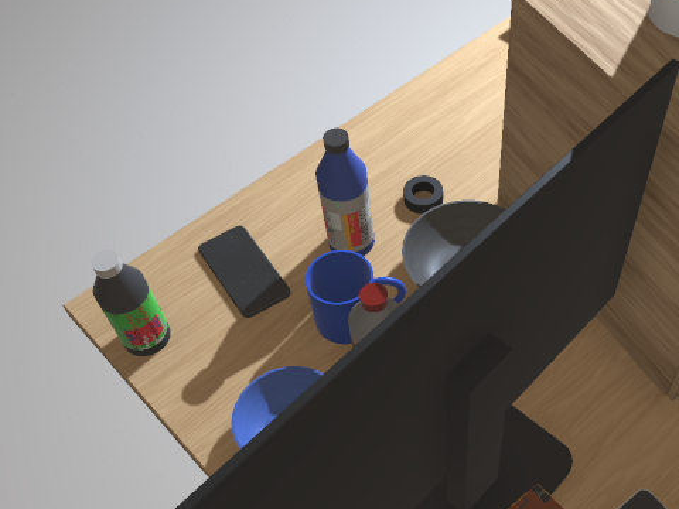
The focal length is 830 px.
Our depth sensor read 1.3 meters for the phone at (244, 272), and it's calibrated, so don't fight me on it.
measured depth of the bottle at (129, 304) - 1.14 meters
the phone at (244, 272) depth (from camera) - 1.3 meters
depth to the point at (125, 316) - 1.15 meters
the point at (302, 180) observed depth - 1.42 meters
